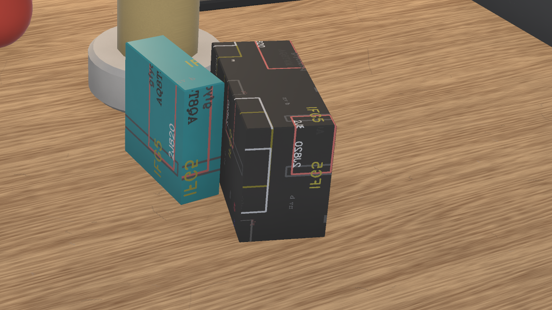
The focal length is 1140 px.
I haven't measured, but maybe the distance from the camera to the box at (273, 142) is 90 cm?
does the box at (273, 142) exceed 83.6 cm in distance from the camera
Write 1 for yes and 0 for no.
0

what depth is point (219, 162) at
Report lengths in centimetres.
About 75 cm

